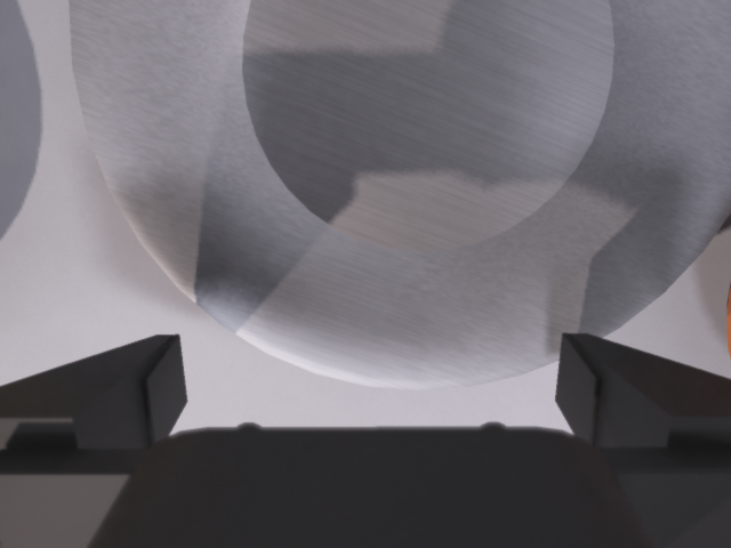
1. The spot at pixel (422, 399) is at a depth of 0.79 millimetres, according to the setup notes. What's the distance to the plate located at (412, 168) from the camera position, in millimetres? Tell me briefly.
Depth: 145 millimetres.
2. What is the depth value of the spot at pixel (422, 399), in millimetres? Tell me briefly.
I think there's been a mix-up: it looks like 171 millimetres, not 0.79 millimetres.
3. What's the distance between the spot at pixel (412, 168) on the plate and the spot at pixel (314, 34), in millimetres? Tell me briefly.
Around 38 millimetres.
